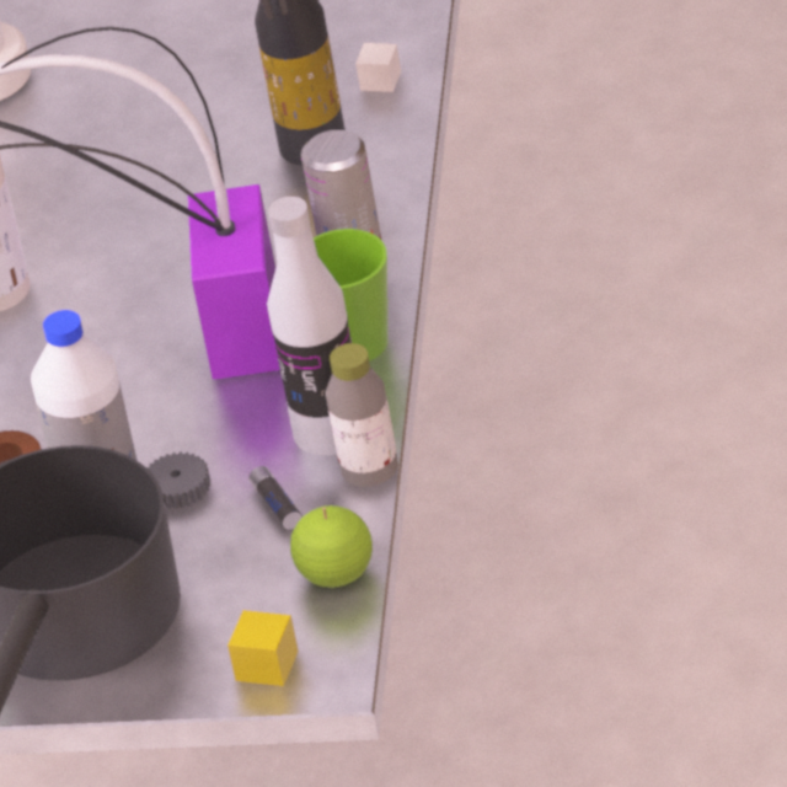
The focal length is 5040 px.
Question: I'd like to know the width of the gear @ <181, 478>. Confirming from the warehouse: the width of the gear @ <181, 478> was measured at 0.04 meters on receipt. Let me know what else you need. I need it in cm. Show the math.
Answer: True size = 4.0 cm (as stated)
There's nothing to calculate: the width is 4.0 cm.
